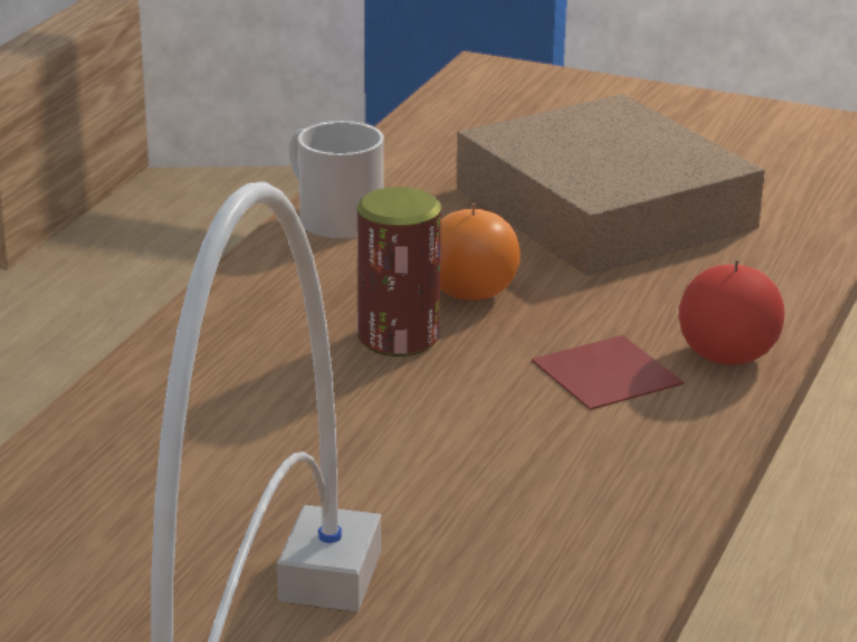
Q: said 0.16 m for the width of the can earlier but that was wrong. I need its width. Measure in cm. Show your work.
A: Depth: about 156.0 cm
Opposite edges: (358, 271), (439, 271)
Apparent size = 439 - 358 = 81 px
Focal length: about 1990 px
True size = depth * apparent size / focal length = 156.0 * 81 / 1990 = 6.3 cm
